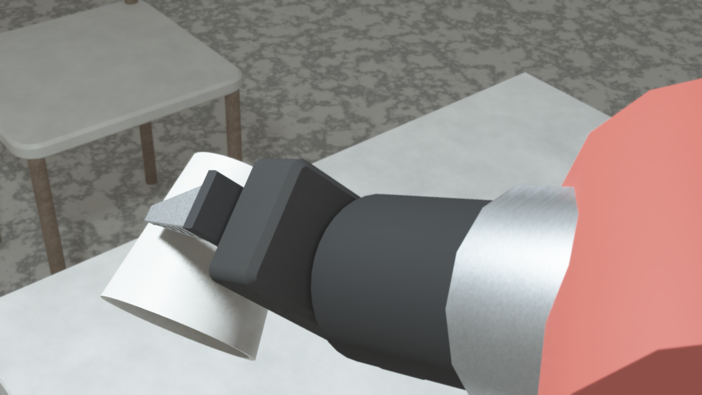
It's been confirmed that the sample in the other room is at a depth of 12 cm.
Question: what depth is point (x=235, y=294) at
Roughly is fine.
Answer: 41 cm

